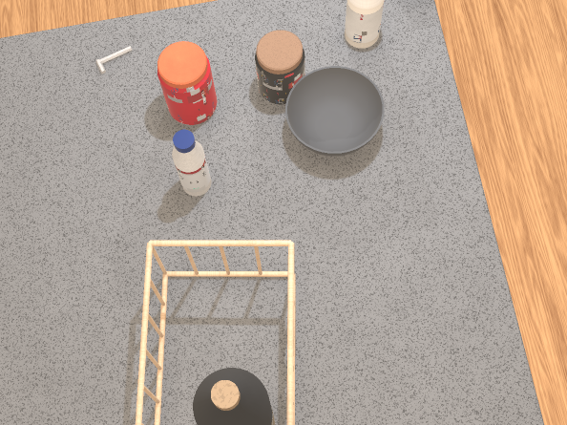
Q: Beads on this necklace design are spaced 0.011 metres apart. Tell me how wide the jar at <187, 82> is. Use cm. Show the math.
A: Depth ≈ 124.4 cm
Edges: (163, 90), (211, 76)
Size in pixels = √((211 − 163)² + (90 − 76)²) = 50 px
Focal length ≈ 840 px
Real size = depth × size in pixels ÷ focal length = 124.4 × 50 ÷ 840 = 7.4 cm
